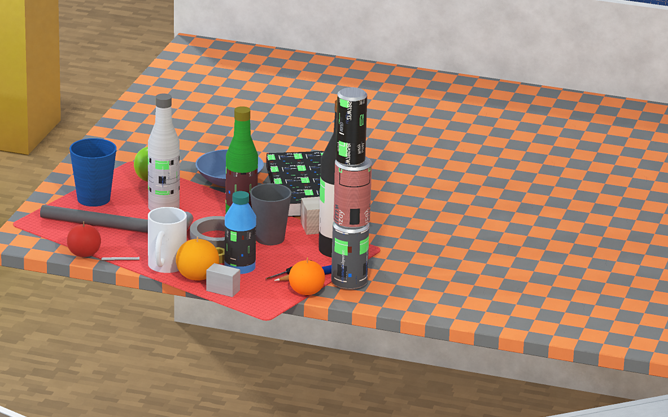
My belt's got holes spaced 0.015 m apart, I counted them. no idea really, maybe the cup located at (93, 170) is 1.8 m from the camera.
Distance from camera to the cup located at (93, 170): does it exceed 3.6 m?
Yes.
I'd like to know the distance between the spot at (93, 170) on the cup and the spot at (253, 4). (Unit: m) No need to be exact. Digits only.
0.9
